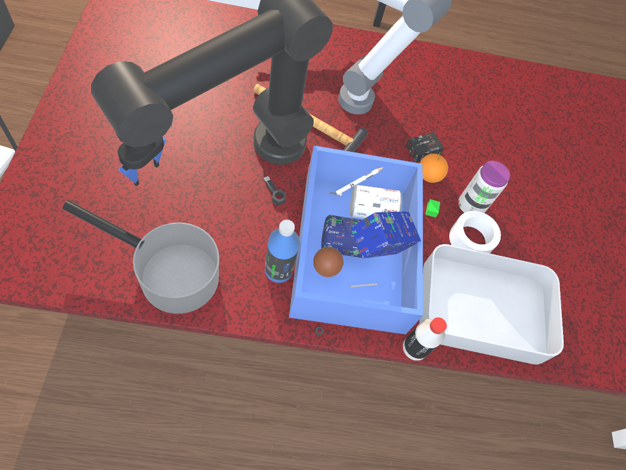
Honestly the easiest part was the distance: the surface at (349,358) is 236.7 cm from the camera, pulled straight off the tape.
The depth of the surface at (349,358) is 236.7 cm.
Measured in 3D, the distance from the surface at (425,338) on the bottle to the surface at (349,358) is 99.4 cm.
